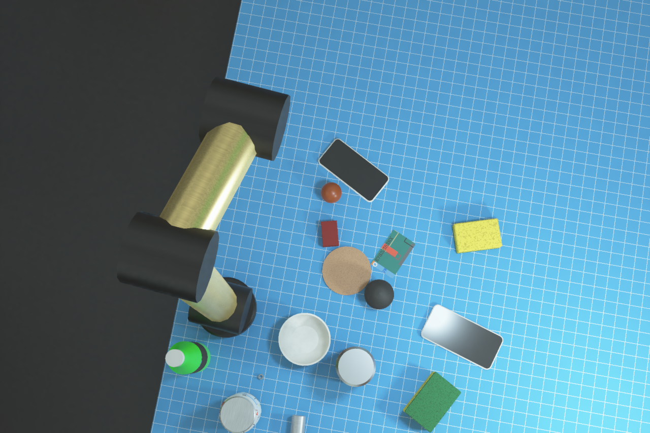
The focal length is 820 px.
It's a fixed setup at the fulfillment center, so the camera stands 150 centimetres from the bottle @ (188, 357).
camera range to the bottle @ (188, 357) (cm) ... 150
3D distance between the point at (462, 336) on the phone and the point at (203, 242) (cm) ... 83.1
